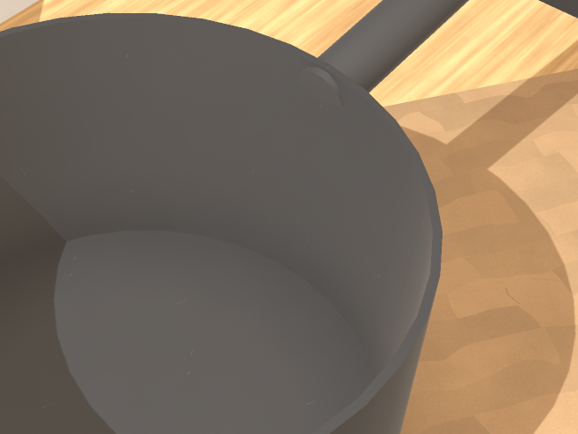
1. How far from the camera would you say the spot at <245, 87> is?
~0.432 m
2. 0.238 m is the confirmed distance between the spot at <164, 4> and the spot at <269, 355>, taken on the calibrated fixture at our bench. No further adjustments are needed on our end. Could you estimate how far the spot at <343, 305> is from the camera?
~0.465 m
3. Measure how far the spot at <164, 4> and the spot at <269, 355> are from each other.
0.238 m
